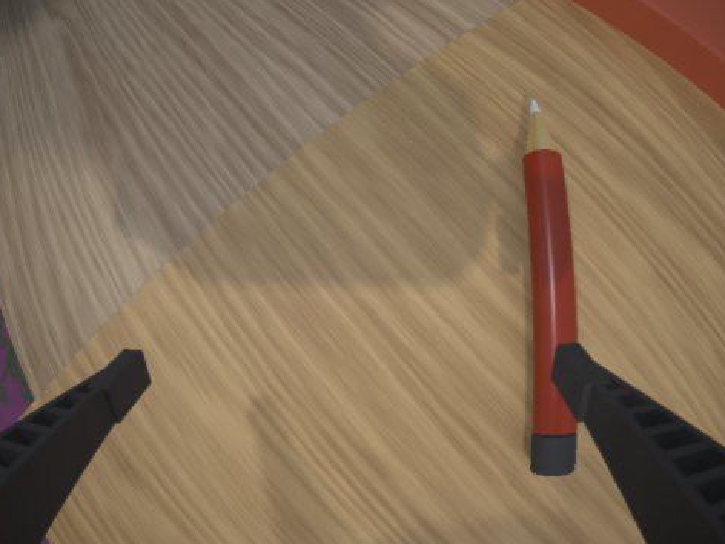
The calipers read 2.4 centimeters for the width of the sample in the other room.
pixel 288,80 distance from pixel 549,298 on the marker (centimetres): 14.6
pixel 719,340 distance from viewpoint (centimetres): 13.8
